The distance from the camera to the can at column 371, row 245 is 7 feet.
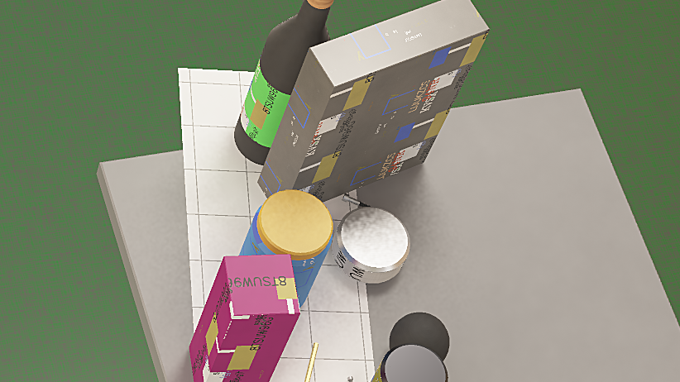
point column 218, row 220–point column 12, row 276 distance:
2 feet
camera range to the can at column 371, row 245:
7 feet
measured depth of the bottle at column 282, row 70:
7 feet
